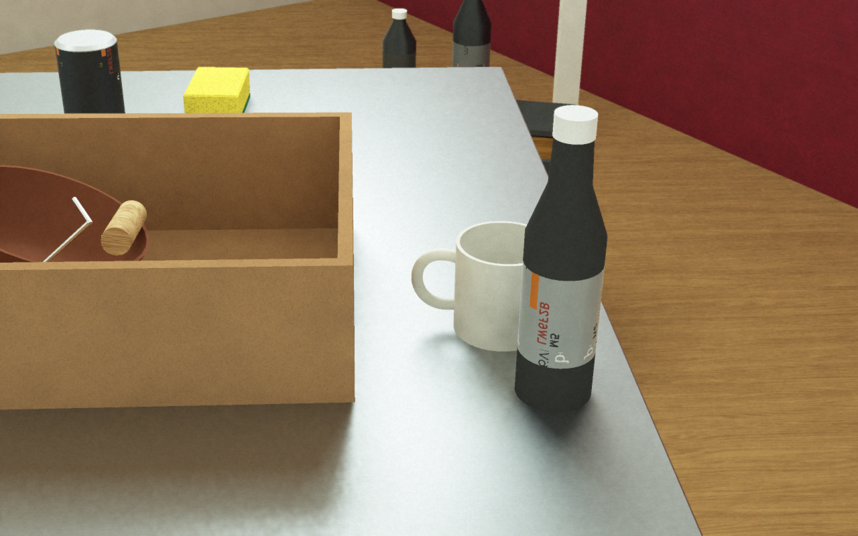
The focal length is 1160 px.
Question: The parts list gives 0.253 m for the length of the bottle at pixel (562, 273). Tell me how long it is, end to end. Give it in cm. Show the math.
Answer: Real size = 25.3 cm (from the question)
So the length is 25.3 cm.
